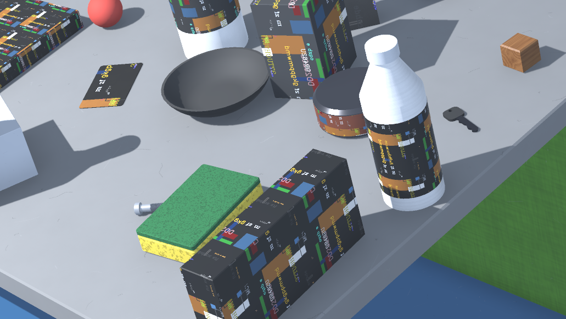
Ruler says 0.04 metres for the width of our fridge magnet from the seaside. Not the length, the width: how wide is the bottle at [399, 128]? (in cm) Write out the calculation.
Distance ≈ 149.0 cm
Edge pixels: (366, 129), (429, 115)
Span in the image = √((429 − 366)² + (129 − 115)²) = 65 px
Focal length ≈ 1620 px
Physical span = distance × span in the image ÷ focal length = 149.0 × 65 ÷ 1620 = 6.0 cm
